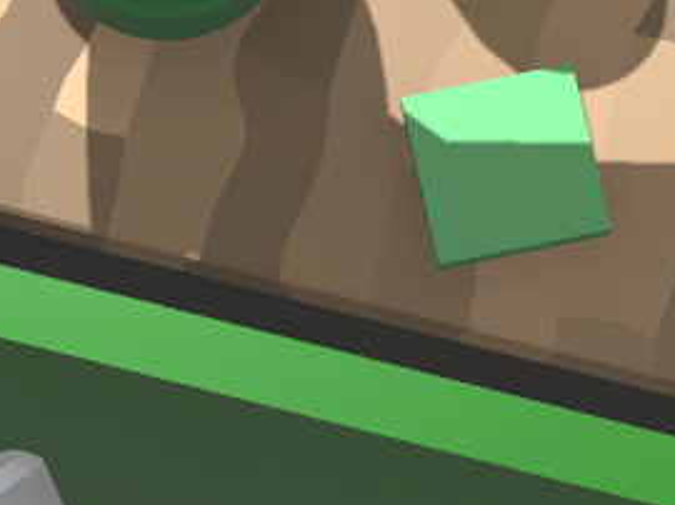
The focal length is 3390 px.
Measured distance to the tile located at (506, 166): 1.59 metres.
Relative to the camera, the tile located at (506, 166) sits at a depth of 1.59 metres.
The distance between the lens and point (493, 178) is 1.59 metres.
